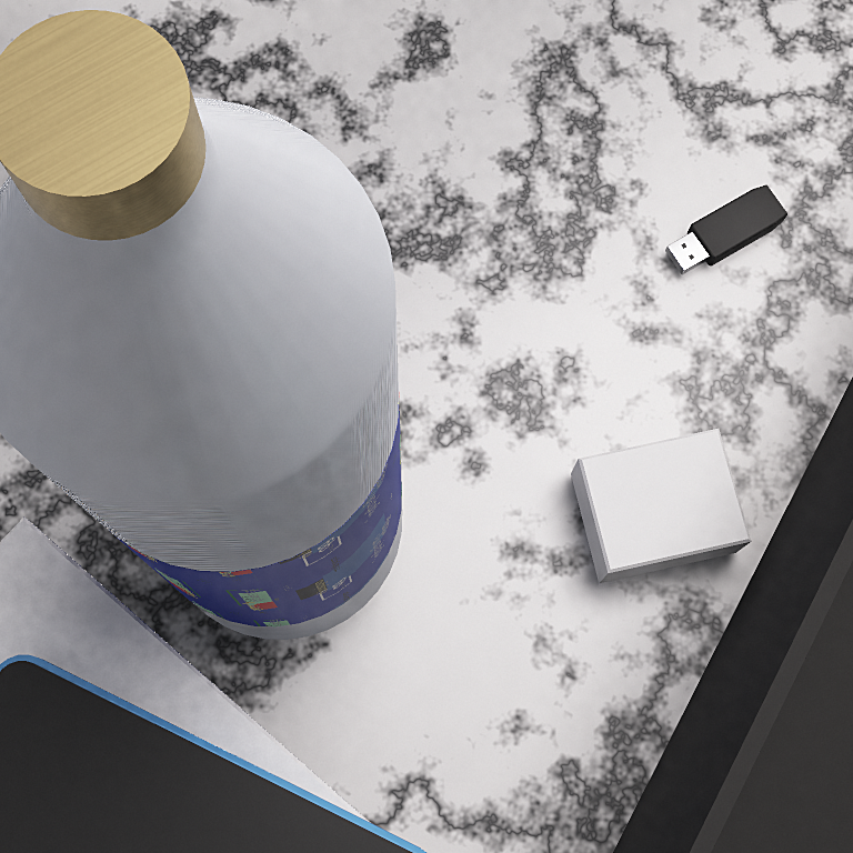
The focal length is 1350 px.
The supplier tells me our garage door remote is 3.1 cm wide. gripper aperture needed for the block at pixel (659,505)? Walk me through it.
Depth: about 47.6 cm
Edges: (583, 522), (735, 488)
Size in pixels = sqrt((735 - 583)^2 + (522 - 488)^2) = 156 px
Actual size = depth * size in pixels / focal length = 47.6 * 156 / 1350 = 5.5 cm
